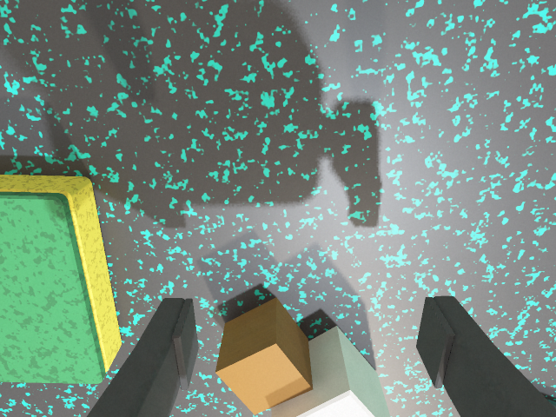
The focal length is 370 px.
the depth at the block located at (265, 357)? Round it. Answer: ~7 inches
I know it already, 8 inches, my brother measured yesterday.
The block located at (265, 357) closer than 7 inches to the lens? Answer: no
